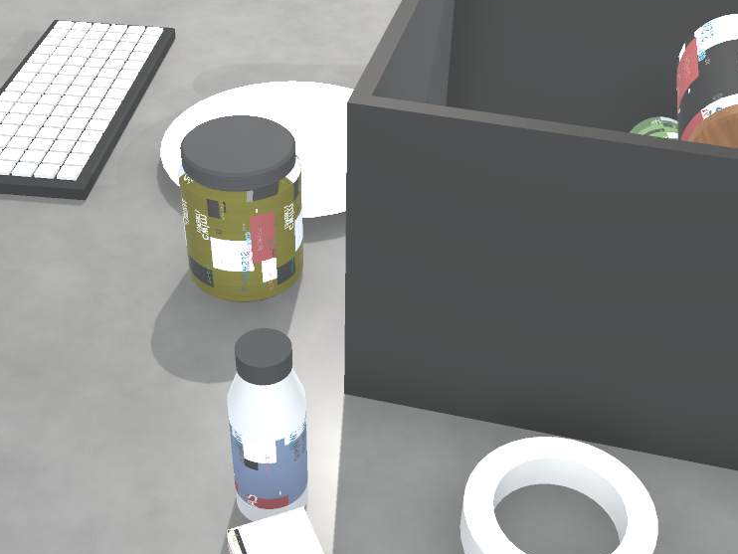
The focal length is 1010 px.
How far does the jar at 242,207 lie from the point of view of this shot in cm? Looks like 68 cm.
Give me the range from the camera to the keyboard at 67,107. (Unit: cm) 91.9 cm from the camera.
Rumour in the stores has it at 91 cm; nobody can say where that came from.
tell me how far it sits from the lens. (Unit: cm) 91.9 cm from the camera.
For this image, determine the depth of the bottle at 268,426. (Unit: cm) Its depth is about 53.4 cm.
